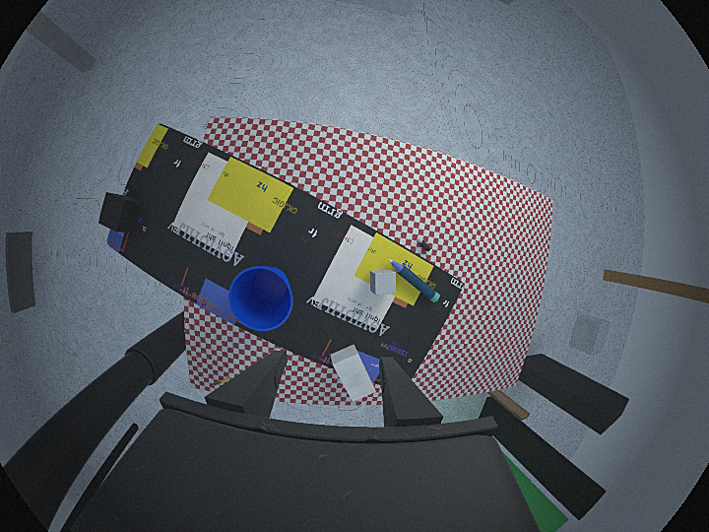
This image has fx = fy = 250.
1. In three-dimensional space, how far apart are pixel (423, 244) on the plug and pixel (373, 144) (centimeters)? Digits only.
20.3
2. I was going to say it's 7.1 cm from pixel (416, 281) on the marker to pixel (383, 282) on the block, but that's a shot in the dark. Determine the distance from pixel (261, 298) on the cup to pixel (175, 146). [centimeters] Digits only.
32.8
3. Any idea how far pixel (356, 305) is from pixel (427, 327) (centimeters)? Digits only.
15.3
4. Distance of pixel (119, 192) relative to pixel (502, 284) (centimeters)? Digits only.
164.5
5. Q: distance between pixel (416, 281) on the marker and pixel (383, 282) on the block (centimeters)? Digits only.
6.8
